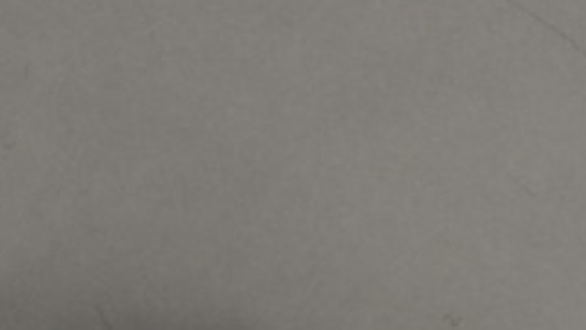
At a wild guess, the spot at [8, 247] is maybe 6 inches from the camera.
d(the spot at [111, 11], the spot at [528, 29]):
3 inches.
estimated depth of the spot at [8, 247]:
7 inches.
